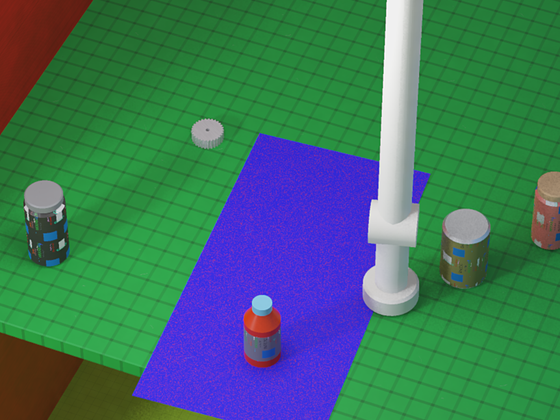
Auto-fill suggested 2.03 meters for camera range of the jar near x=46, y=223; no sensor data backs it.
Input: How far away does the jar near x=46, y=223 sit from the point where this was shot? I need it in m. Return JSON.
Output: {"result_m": 3.98}
